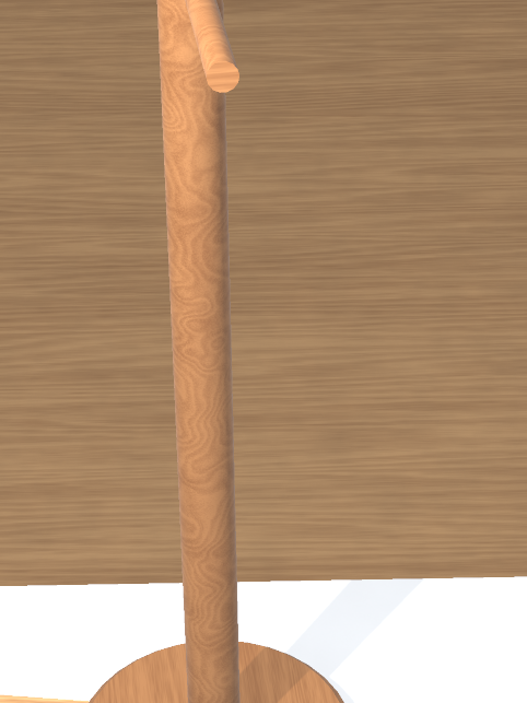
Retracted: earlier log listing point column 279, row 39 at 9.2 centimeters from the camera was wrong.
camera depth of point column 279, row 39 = 303.9 centimeters.
